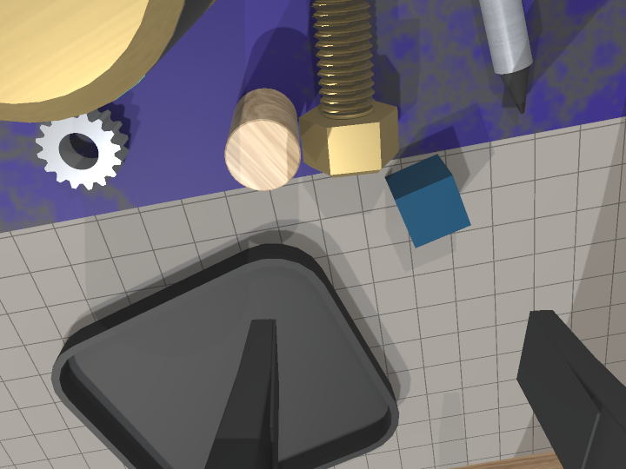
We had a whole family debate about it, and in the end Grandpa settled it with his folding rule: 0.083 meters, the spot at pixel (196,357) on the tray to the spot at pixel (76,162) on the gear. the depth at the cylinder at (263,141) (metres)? It's 0.143 meters away.
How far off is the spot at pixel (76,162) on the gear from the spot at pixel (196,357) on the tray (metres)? Straight line: 0.083 meters.
